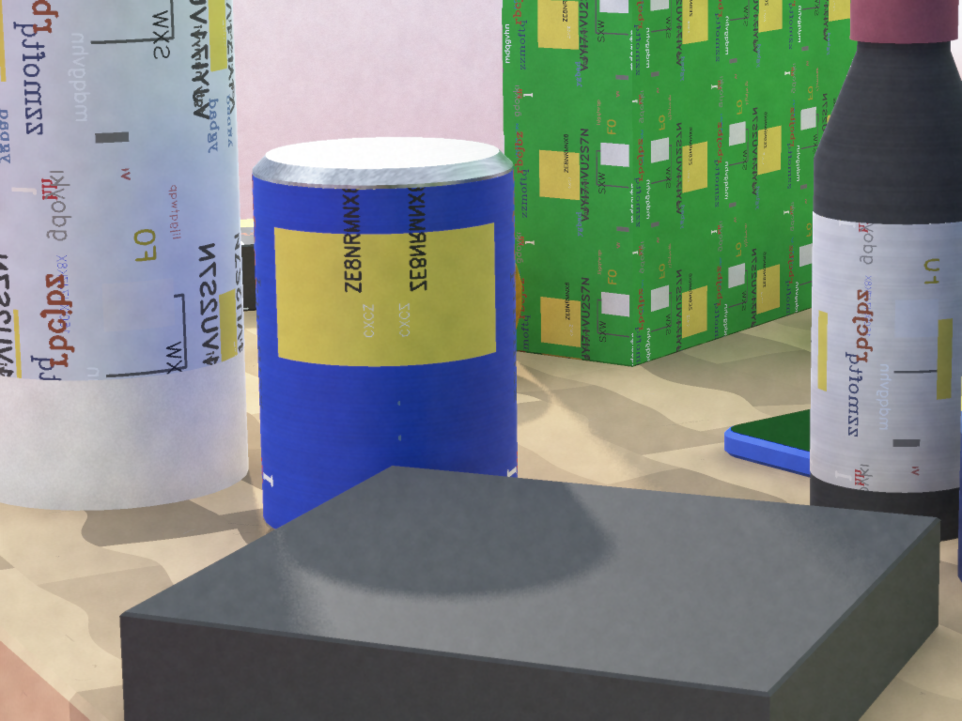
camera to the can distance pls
717 millimetres
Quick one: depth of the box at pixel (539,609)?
591 millimetres
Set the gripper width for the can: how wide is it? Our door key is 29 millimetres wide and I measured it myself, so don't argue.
73 millimetres
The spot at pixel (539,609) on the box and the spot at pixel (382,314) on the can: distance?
149 millimetres
